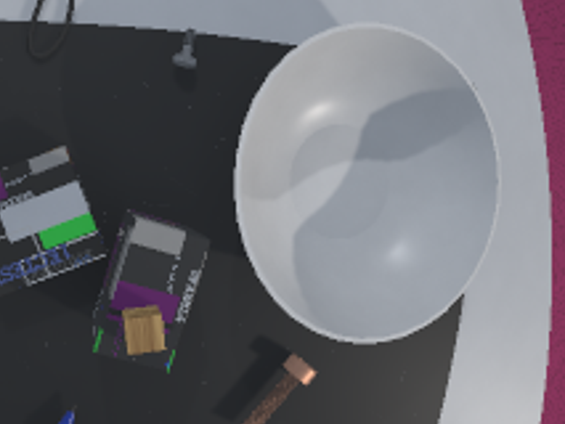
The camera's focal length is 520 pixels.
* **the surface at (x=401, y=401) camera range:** 41.1 centimeters
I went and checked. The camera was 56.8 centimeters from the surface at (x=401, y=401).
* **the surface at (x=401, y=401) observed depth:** 56.8 centimeters
